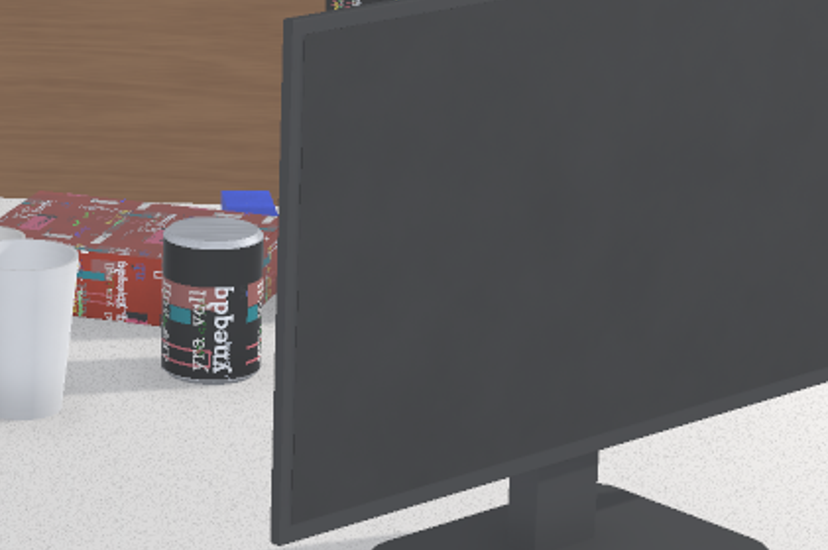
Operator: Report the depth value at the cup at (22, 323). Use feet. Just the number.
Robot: 7.9
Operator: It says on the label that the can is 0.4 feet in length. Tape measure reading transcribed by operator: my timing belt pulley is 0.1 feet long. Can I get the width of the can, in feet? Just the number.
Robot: 0.2
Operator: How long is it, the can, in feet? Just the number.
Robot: 0.4
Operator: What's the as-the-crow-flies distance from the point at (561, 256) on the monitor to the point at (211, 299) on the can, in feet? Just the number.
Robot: 1.4
